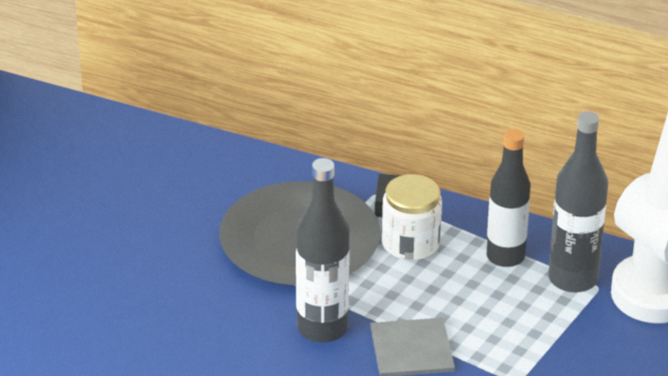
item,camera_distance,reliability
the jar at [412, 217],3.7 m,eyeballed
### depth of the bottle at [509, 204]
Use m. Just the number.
3.39

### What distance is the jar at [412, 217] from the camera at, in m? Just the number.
3.42

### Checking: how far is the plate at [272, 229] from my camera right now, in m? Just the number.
3.52

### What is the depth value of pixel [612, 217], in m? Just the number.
3.94

